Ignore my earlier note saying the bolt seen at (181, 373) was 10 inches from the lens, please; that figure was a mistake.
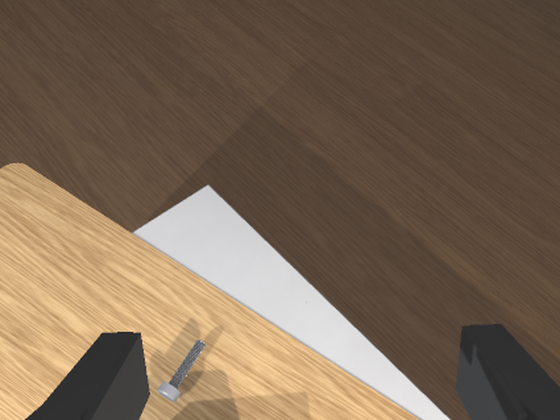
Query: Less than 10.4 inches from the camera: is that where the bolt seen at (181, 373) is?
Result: no
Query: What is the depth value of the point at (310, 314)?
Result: approx. 18.5 inches
